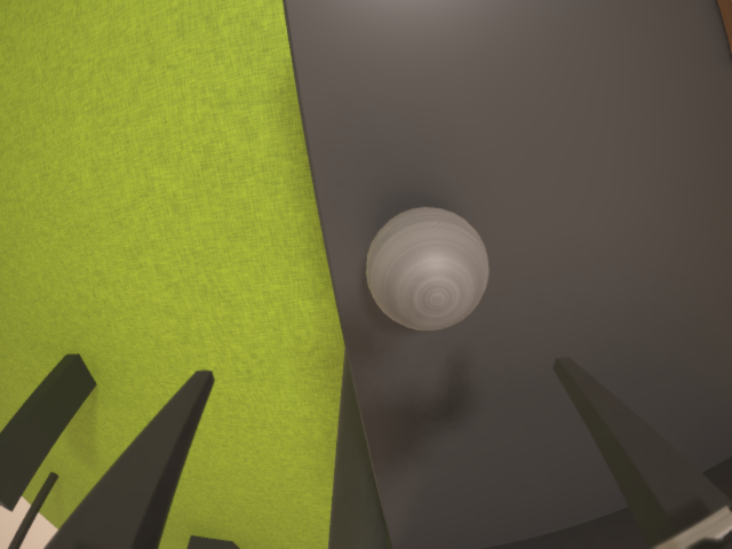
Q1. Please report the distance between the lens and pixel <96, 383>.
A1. about 125.5 centimeters

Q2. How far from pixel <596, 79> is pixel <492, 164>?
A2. about 7.7 centimeters

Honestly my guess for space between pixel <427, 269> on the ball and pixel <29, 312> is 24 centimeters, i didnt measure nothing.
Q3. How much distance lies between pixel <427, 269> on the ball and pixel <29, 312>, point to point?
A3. about 176.4 centimeters

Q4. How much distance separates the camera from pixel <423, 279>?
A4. about 13.7 centimeters

